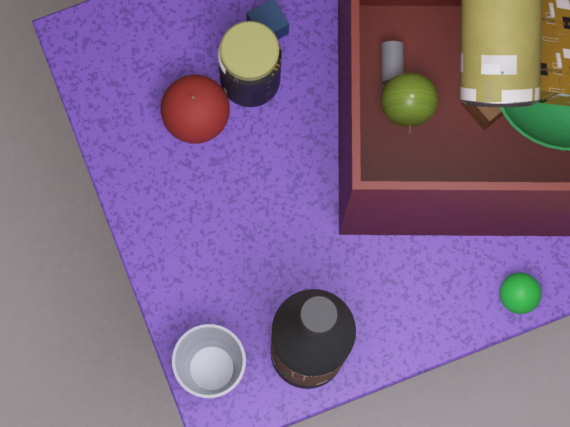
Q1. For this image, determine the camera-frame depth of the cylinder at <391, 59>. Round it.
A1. Around 1.47 m.

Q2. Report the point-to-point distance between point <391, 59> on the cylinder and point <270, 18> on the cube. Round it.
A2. Around 0.14 m.

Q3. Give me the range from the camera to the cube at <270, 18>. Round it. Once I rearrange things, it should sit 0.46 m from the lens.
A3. Around 1.47 m.

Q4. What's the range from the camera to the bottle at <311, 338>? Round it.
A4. Around 1.18 m.

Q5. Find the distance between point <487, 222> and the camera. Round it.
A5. Around 1.39 m.

